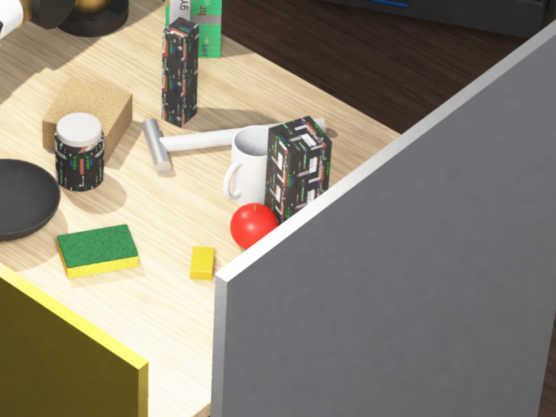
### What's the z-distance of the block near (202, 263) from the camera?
Around 11.4 feet

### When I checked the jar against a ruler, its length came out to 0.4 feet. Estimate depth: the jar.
Around 11.4 feet

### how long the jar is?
0.4 feet

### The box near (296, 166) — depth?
Around 11.1 feet

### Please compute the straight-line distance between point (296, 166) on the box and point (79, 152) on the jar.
Around 1.1 feet

